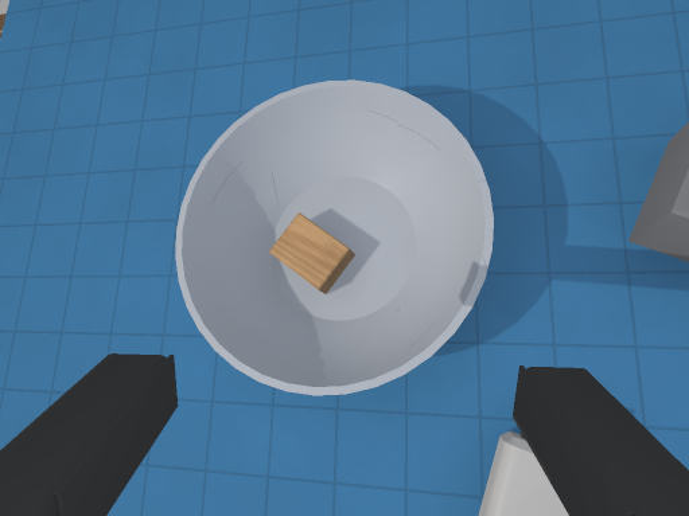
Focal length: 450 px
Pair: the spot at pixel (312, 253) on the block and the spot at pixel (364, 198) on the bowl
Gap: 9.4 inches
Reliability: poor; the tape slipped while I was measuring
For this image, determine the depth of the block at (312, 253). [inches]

Around 7.7 inches

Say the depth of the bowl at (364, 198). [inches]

Around 8.4 inches

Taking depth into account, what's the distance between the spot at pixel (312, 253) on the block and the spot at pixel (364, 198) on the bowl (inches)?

Around 1.5 inches

